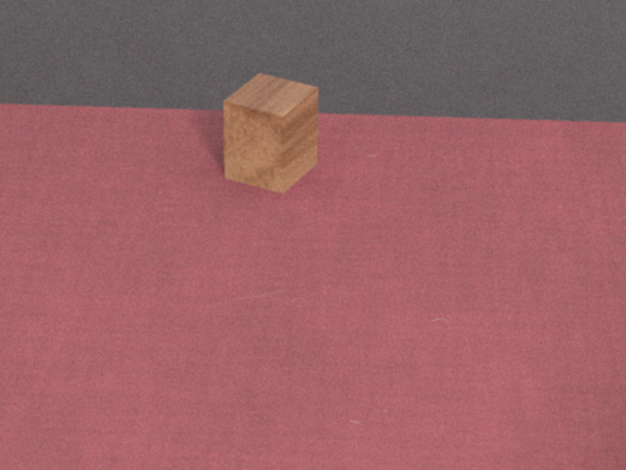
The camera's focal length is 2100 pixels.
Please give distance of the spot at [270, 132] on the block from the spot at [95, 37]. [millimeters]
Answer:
360 millimetres.
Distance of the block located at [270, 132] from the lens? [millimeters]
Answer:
818 millimetres.
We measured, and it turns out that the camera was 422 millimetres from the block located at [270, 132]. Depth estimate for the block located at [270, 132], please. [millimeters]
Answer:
422 millimetres.
